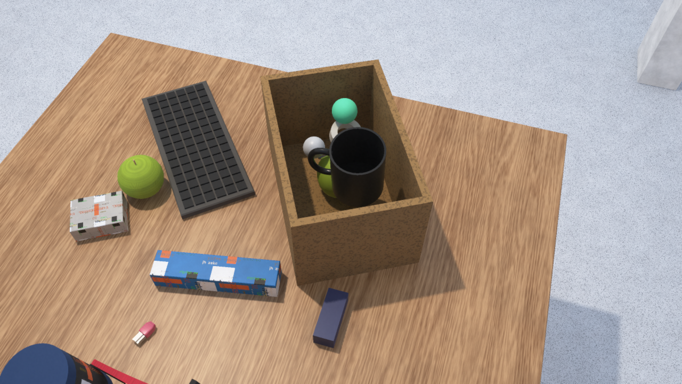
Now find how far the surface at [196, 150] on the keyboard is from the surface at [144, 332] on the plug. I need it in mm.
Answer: 348 mm.
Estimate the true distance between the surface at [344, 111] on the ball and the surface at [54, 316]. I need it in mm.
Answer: 549 mm.
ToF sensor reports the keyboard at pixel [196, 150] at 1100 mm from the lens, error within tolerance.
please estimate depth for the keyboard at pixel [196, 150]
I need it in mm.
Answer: 1100 mm.
